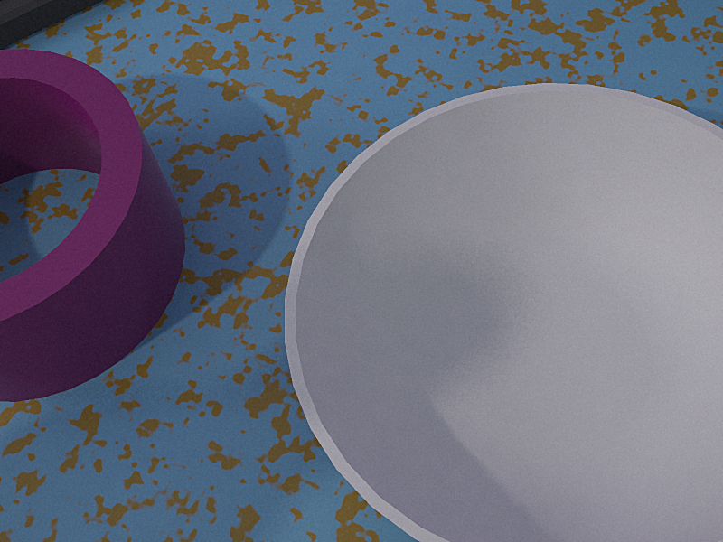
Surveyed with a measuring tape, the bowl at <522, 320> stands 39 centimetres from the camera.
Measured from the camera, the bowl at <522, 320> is 39 centimetres away.
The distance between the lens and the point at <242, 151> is 45 centimetres.
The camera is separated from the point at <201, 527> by 37 centimetres.
